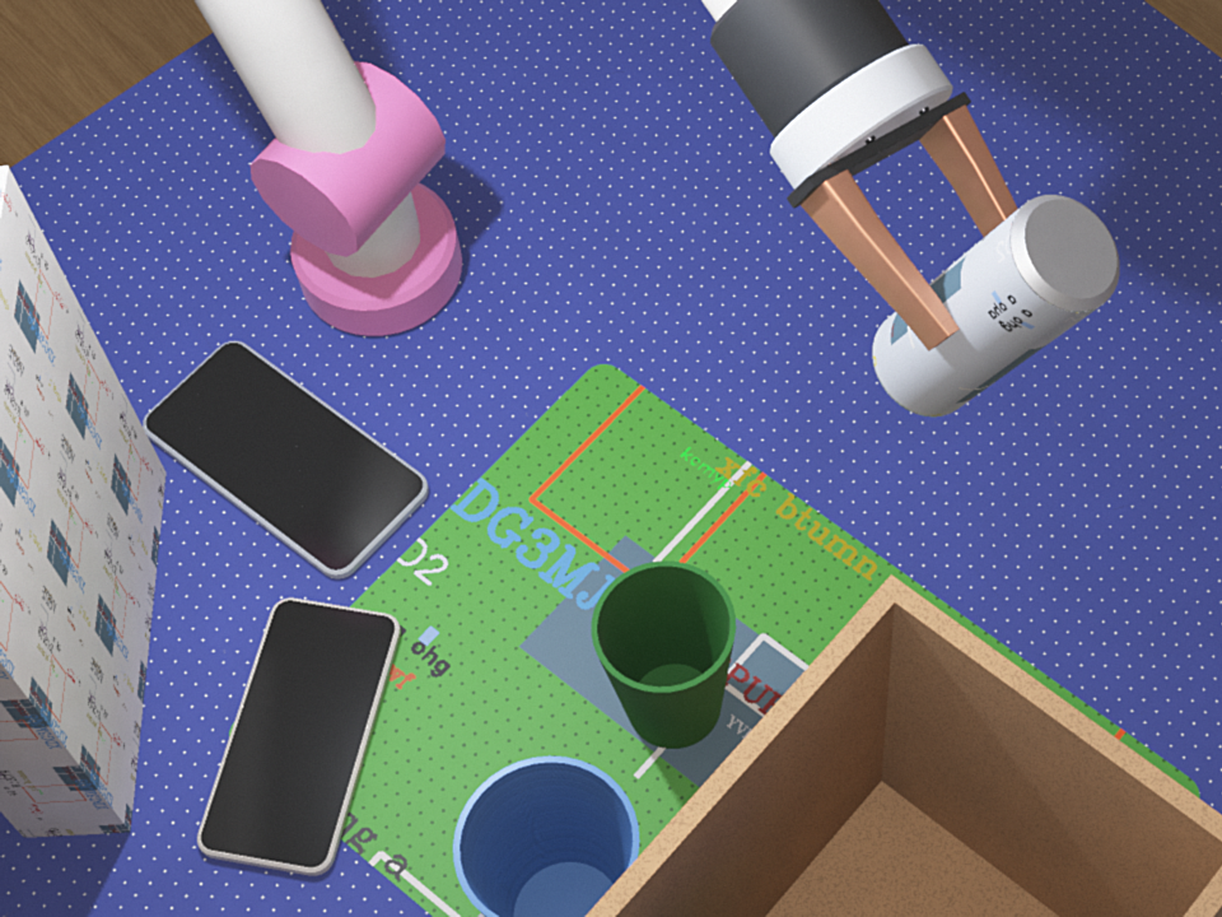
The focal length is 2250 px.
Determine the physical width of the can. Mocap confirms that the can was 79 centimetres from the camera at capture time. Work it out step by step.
Distance = 79.0 cm (from the question)
Edges: (956, 261), (1032, 353)
Span in the image = sqrt((1032 - 956)^2 + (353 - 261)^2) = 119 px
True span = distance * span in the image / focal length = 79.0 * 119 / 2250 = 4.2 cm
